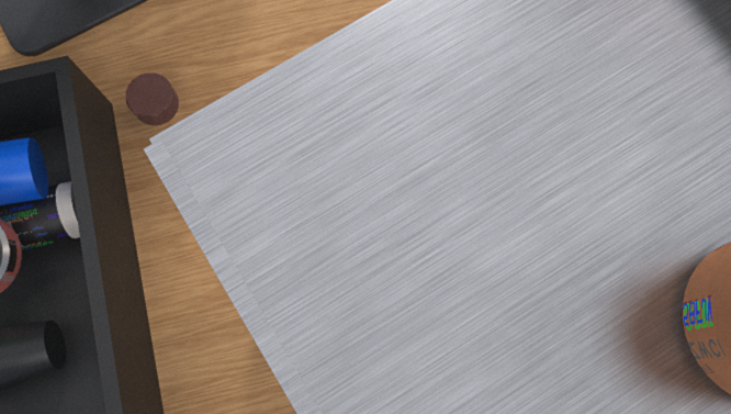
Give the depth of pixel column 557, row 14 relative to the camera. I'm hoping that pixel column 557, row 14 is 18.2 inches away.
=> approx. 14.9 inches
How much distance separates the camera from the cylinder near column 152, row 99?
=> approx. 30.4 inches
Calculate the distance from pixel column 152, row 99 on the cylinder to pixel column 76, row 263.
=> approx. 7.5 inches
